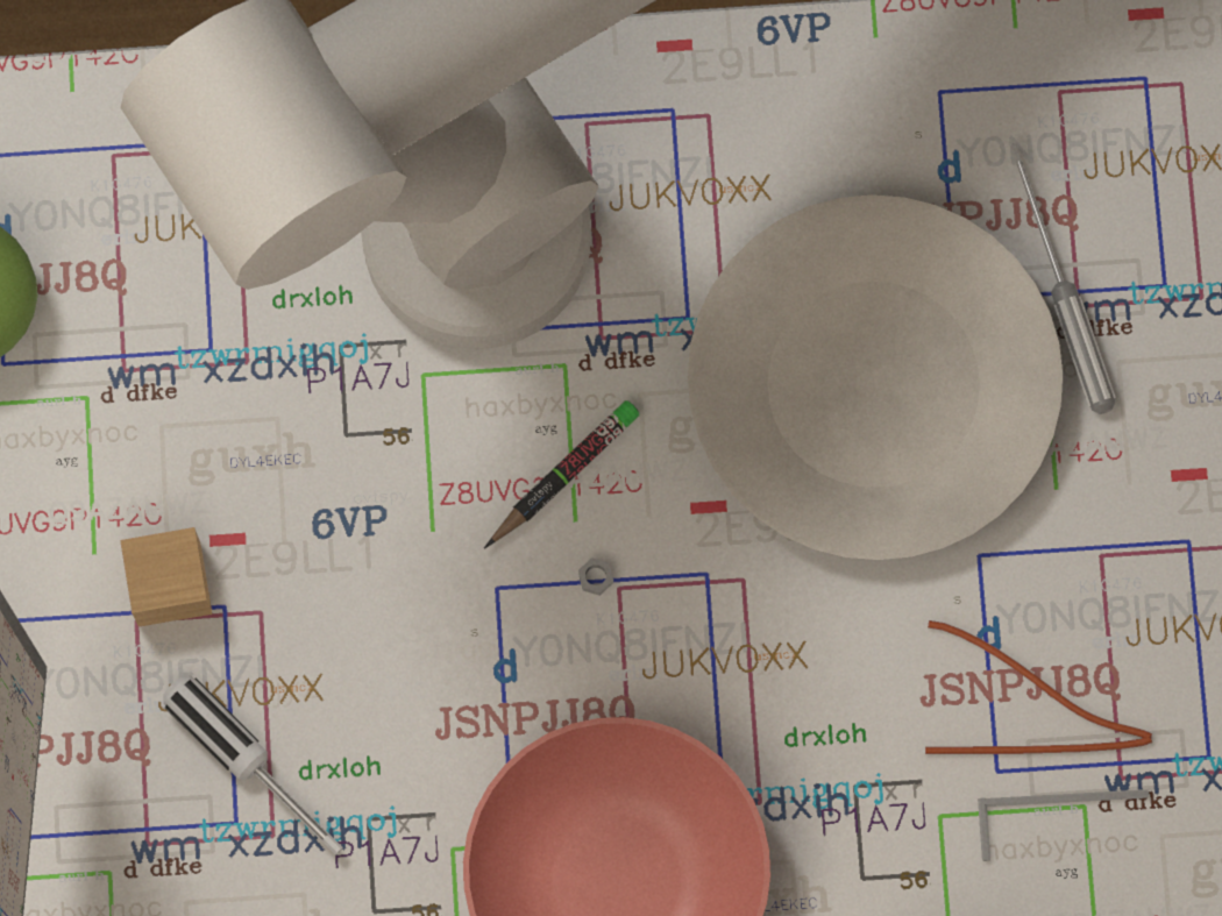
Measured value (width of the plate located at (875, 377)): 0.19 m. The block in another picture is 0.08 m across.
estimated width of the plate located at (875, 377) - 0.19 m
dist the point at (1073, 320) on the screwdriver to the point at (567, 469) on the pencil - 0.27 m
